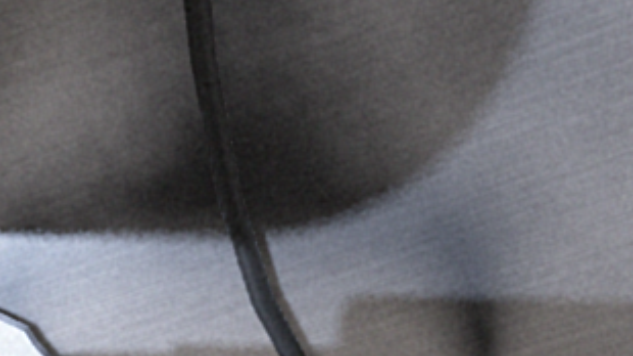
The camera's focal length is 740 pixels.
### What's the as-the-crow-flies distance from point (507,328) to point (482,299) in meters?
A straight line from point (507,328) to point (482,299) would be 0.007 meters long.

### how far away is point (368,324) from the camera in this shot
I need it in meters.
The camera is separated from point (368,324) by 0.115 meters.

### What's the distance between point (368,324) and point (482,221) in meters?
The 3D distance between point (368,324) and point (482,221) comes to 0.023 meters.

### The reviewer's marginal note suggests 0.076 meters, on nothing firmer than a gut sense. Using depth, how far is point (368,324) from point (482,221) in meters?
As the crow flies, point (368,324) to point (482,221) is 0.023 meters.

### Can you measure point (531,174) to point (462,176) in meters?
The vector from point (531,174) to point (462,176) has a length of 0.01 meters.

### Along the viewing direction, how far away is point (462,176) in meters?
Point (462,176) is at a depth of 0.109 meters.

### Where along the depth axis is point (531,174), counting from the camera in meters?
The depth of point (531,174) is 0.11 meters.

